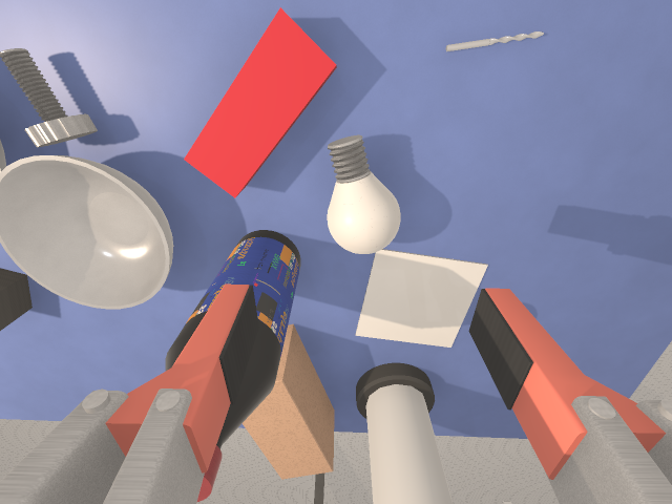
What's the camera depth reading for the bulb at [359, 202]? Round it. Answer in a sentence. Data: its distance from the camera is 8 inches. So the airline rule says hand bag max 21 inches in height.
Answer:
Measured from the camera, the bulb at [359, 202] is 8 inches away.
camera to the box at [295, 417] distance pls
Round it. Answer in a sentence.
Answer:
Measured from the camera, the box at [295, 417] is 11 inches away.
